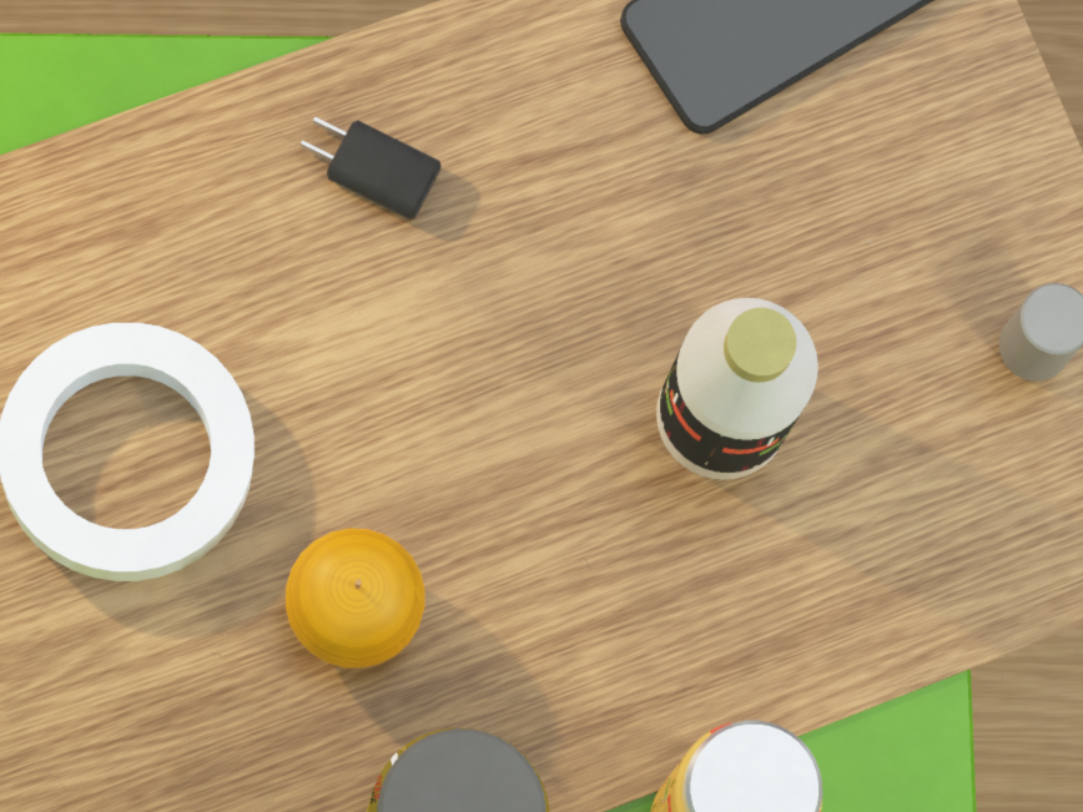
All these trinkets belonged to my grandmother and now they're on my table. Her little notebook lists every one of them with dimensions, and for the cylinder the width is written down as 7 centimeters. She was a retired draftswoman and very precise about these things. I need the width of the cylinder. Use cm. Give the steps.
Physical size ≈ 7.0 cm, as given
Answer: 7.0 cm
